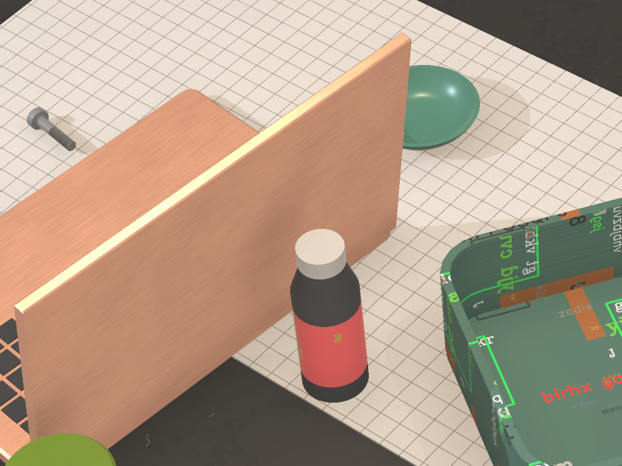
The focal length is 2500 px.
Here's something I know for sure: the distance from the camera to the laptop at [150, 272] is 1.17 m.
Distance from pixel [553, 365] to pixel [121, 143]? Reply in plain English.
It comes to 0.29 m.
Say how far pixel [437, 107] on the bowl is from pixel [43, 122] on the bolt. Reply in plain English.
Straight line: 0.22 m.
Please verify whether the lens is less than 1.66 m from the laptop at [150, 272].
yes
